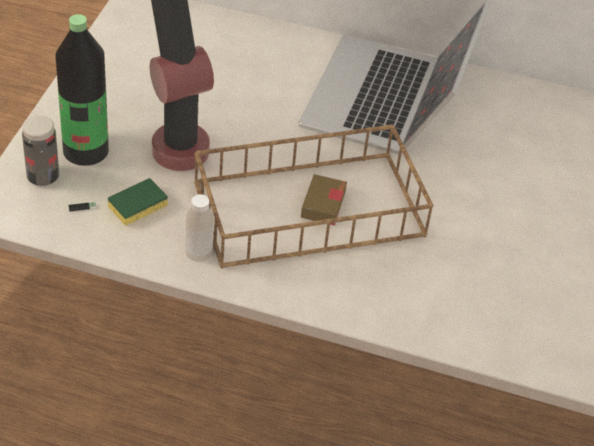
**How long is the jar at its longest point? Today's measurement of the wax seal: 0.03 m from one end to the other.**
0.13 m

